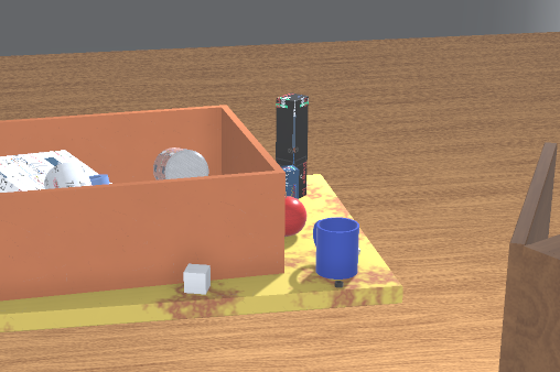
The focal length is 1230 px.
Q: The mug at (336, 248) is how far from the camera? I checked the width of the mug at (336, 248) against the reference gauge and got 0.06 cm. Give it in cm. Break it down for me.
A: 0.06 cm can't be right, so I'll go by the picture.
Real size ≈ 6.4 cm
Opposite edges: (316, 248), (357, 248)
Size in the image = 357 - 316 = 41 px
Depth = focal length * real size / size in the image = 1230 * 6.4 / 41 = 192.0 cm
